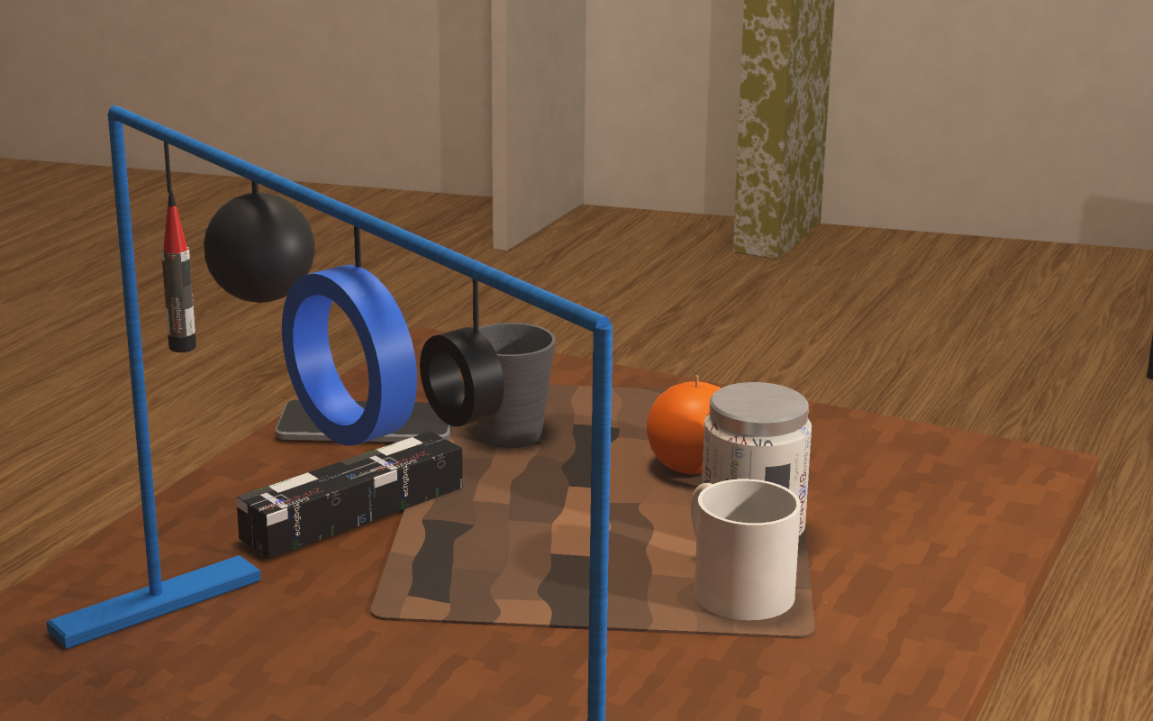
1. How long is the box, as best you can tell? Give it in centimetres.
about 19.8 cm
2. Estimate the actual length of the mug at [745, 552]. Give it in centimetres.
about 10.9 cm
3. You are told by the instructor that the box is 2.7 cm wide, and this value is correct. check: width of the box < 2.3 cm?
no
